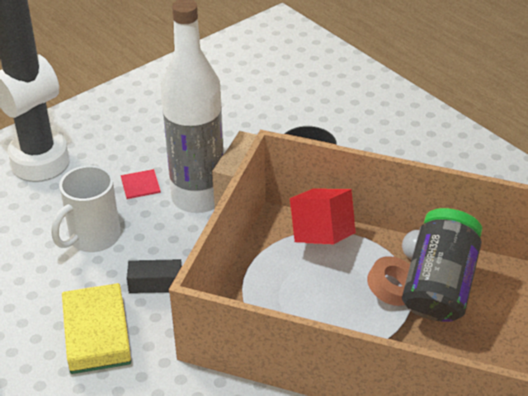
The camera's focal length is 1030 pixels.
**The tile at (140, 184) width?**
Probably around 0.048 m.

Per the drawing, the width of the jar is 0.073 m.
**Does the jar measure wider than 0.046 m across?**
Yes.

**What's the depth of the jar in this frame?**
Depth: 1.172 m.

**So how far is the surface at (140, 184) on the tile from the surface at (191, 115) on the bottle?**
It comes to 0.188 m.

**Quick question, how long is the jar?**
0.13 m.

